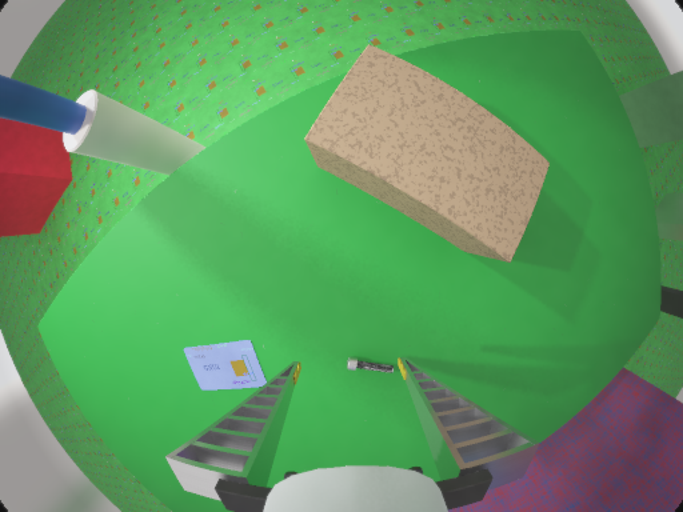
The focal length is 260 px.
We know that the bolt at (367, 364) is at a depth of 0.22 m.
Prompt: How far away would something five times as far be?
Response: 1.1 m

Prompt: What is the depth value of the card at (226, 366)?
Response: 0.232 m

